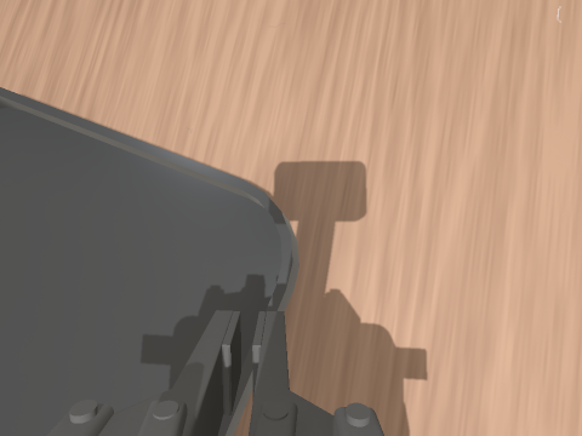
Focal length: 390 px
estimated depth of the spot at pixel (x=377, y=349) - 175 mm
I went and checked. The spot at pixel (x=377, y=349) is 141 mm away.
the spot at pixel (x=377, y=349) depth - 141 mm
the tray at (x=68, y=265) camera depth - 163 mm
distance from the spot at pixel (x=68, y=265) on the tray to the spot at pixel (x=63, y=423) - 122 mm
